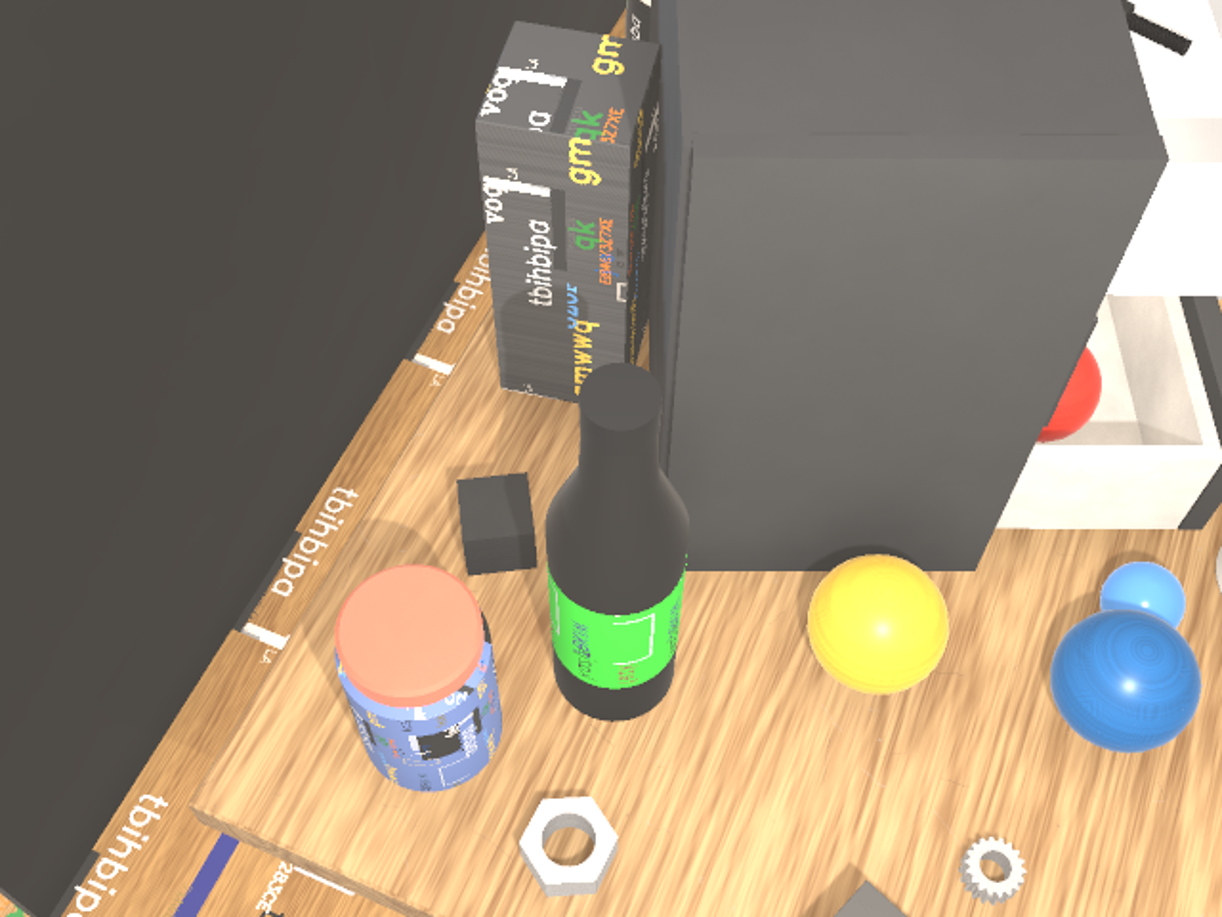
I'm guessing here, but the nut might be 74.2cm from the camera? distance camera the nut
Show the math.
Real size ≈ 4.3 cm
Endpoints: (520, 846), (617, 846)
Size in pixels = 617 - 520 = 97 px
Focal length ≈ 1430 px
Depth = focal length · real size / size in pixels = 1430 · 4.3 / 97 = 63.4 cm
